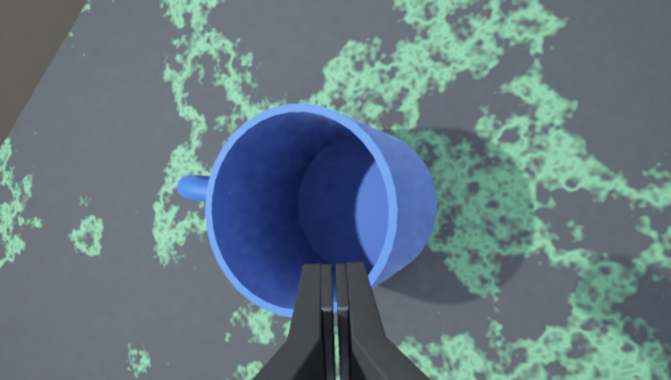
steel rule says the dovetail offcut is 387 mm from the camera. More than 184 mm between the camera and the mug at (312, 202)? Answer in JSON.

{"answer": true}

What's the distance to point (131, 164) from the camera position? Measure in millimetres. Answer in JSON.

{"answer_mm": 298}

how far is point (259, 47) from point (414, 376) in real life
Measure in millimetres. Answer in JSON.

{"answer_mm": 227}

